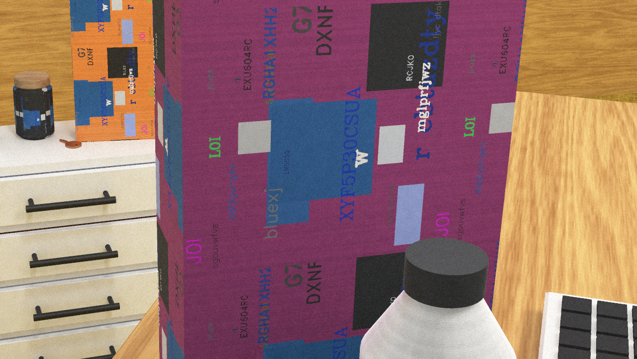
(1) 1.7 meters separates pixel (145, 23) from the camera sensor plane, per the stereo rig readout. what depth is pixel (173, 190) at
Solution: ~0.467 meters
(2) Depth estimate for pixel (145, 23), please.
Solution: 1.7 meters
